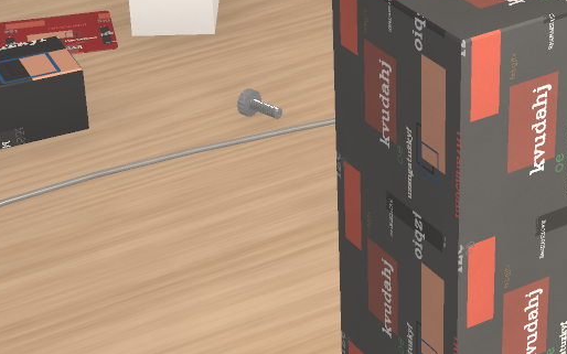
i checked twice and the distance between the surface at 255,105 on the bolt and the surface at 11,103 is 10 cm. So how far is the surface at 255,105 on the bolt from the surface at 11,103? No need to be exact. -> 10 cm
